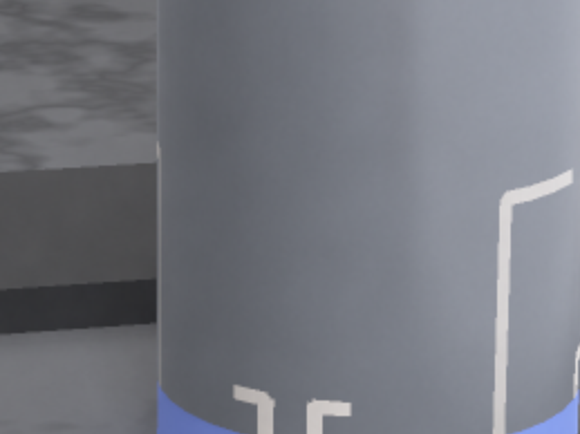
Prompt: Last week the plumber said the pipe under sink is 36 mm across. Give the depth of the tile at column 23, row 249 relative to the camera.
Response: around 497 mm

